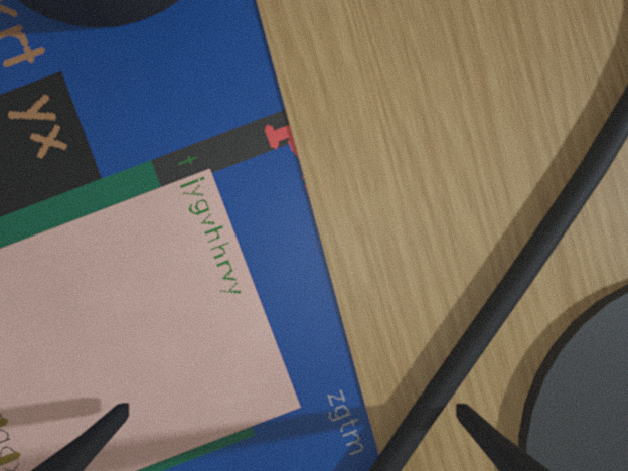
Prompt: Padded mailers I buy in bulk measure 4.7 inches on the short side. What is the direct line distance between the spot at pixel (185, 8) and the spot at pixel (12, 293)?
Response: roughly 3.4 inches

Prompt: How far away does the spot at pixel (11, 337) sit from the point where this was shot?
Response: Roughly 4.2 inches.

